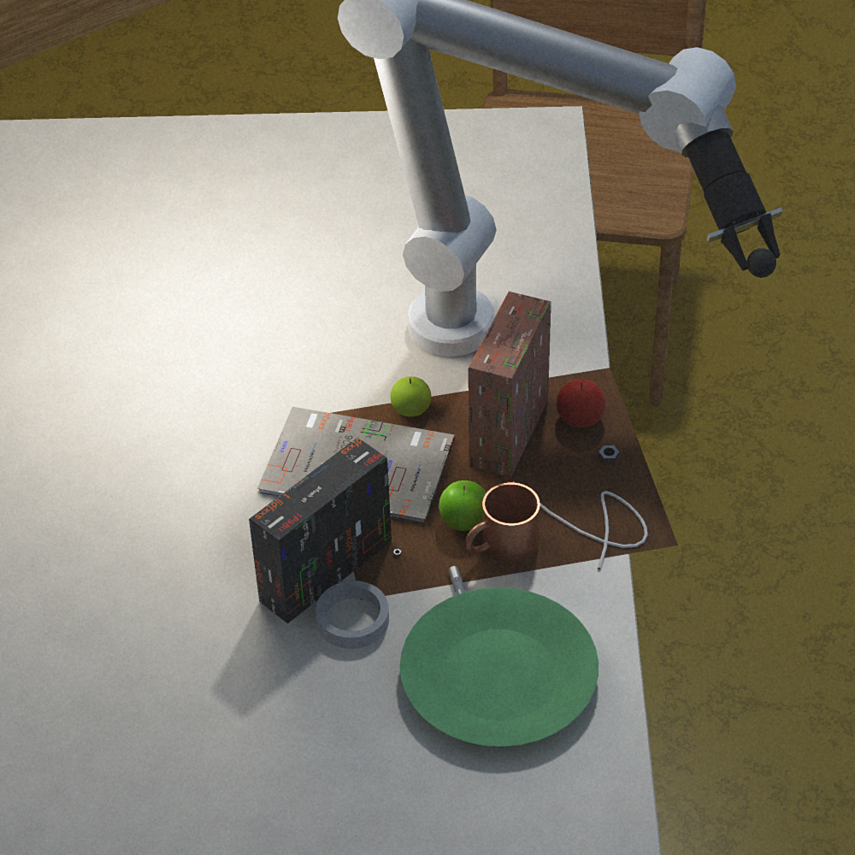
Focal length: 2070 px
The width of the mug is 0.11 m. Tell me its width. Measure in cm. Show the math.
Real size = 11.0 cm (your figure)
No estimate is needed, so the answer is 11.0 cm.
